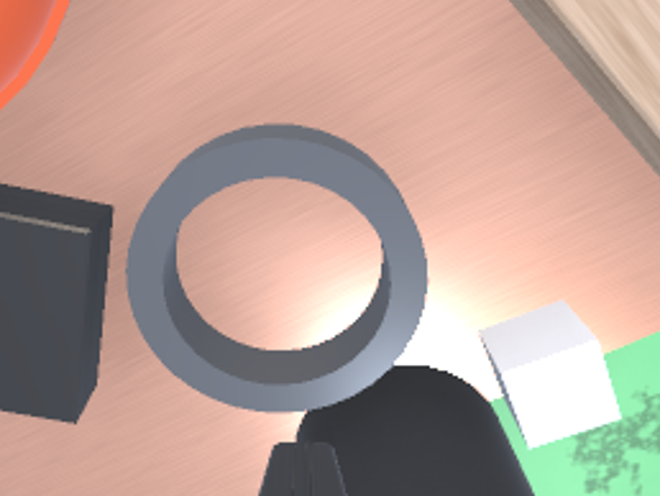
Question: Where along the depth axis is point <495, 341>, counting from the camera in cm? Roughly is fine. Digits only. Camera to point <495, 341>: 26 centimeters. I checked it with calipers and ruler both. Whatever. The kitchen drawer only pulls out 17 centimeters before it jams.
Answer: 26

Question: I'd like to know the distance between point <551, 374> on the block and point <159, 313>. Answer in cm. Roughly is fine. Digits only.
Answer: 15

